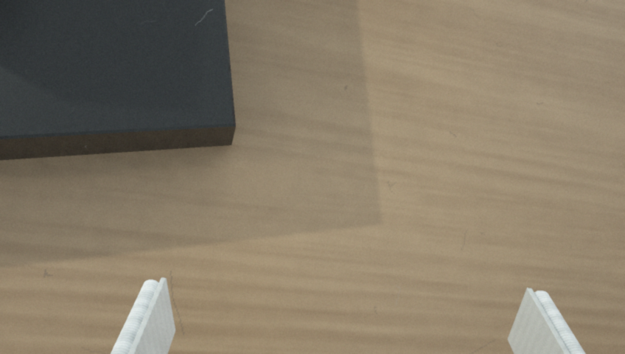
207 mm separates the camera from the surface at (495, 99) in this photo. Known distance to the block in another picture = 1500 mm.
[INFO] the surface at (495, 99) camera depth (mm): 207
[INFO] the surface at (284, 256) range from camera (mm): 179
